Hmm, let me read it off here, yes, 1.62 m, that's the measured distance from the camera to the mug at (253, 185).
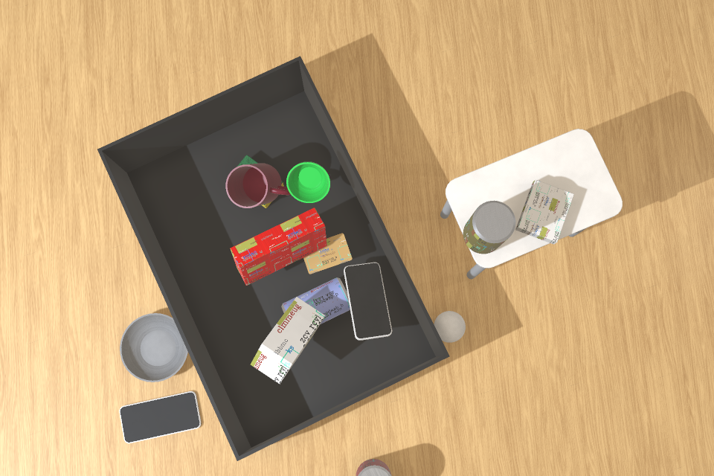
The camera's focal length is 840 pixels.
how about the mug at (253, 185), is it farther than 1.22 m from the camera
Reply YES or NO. YES
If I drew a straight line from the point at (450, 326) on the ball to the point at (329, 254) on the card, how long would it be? approximately 0.26 m
